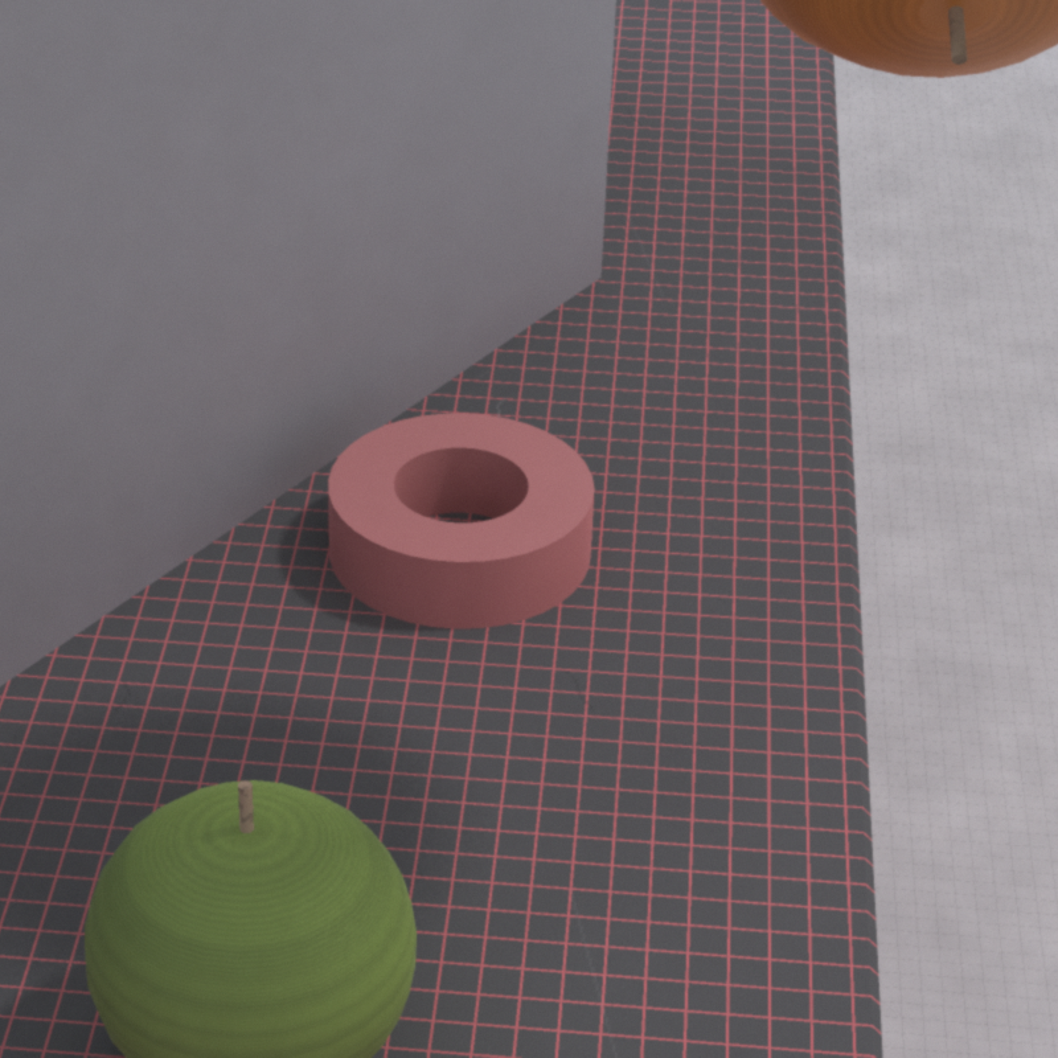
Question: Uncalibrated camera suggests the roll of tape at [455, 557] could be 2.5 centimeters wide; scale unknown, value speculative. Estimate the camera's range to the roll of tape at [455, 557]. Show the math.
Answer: True size ≈ 6.1 cm
Edge pixels: (329, 520), (591, 520)
Apparent size = 591 - 329 = 262 px
Focal length ≈ 2730 px
Depth = focal length * true size / apparent size = 2730 * 6.1 / 262 = 63.6 cm
